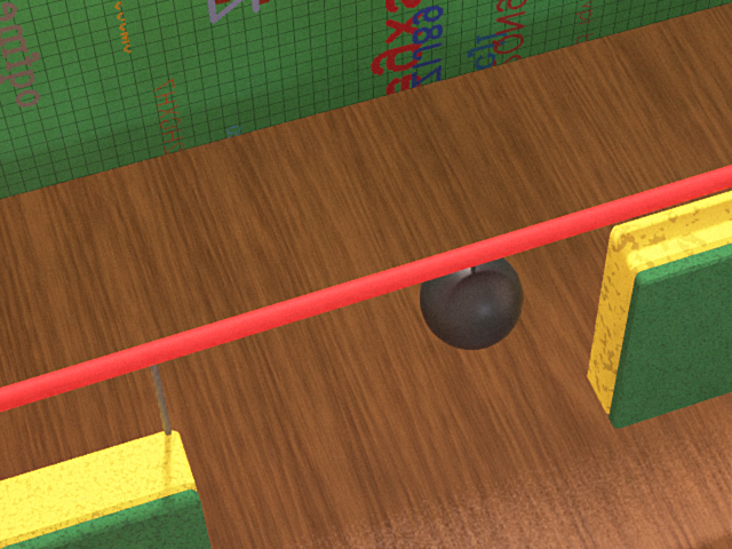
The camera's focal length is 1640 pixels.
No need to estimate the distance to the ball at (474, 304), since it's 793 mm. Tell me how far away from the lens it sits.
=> 793 mm
